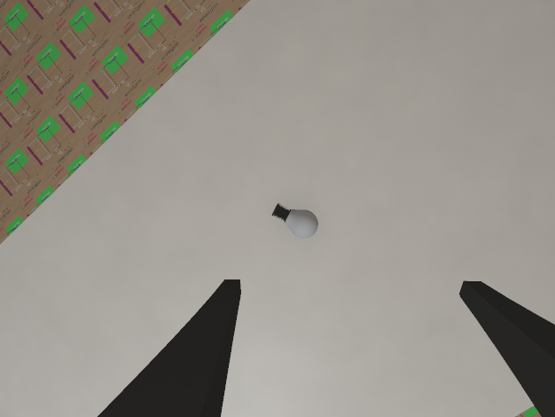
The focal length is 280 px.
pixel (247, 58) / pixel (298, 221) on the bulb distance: 7.7 in.
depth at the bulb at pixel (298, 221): 12 in.
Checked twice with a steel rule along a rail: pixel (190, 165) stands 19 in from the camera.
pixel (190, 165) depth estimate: 19 in.
